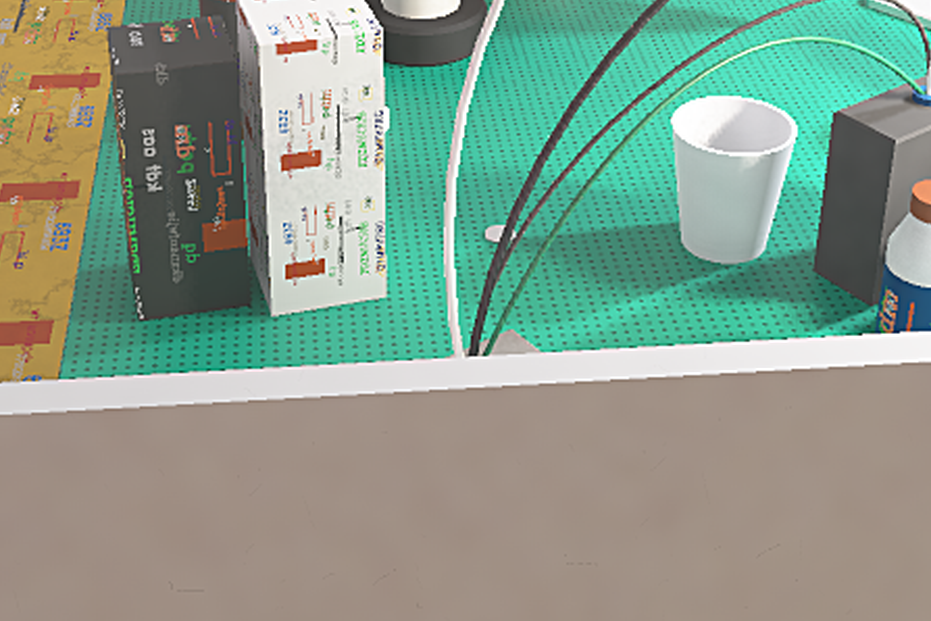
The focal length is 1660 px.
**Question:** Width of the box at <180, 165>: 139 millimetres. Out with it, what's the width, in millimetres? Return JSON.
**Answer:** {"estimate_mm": 139}

